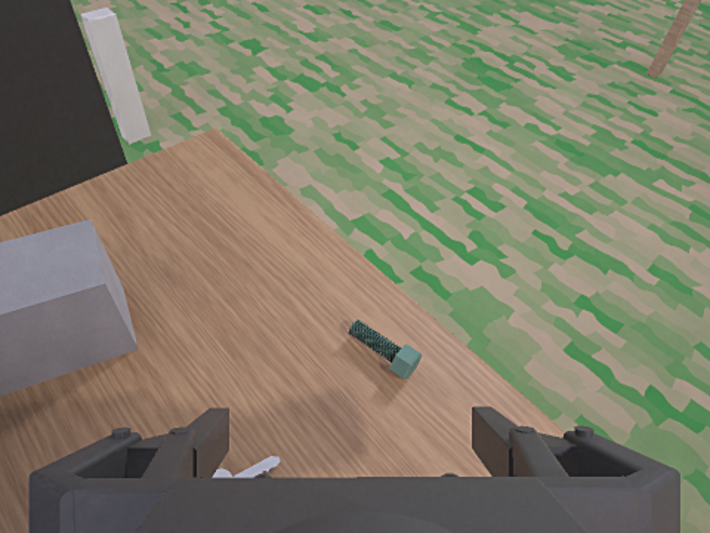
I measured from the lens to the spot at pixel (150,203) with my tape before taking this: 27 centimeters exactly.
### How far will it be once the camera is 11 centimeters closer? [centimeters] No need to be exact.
That comes to 16 centimeters.

